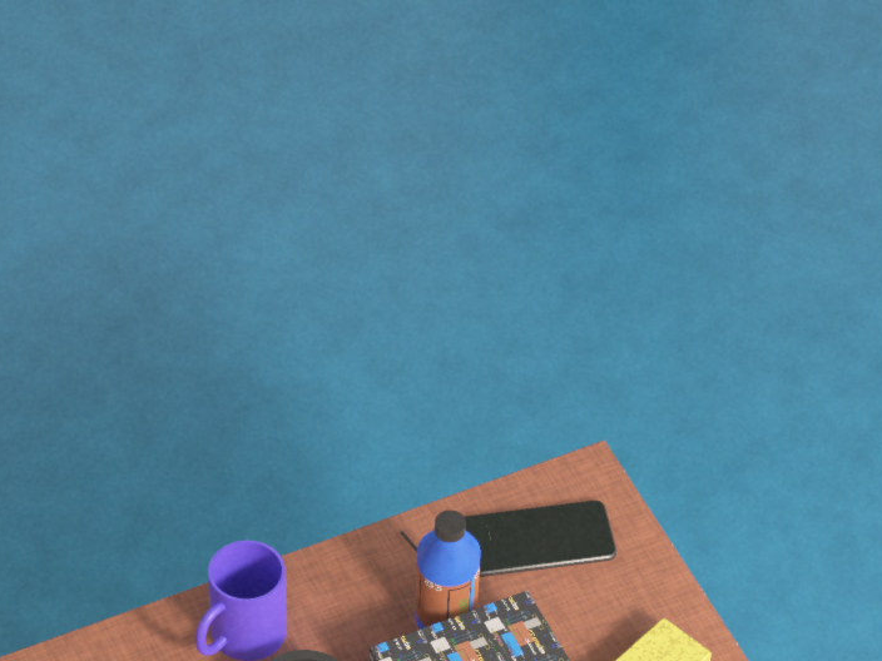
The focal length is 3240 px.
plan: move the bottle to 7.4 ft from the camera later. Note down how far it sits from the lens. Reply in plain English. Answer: 10.3 ft or so.
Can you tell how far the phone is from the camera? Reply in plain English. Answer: I'd estimate 10.8 ft.
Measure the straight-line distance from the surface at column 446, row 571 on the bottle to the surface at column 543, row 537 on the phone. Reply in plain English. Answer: Roughly 0.6 ft.
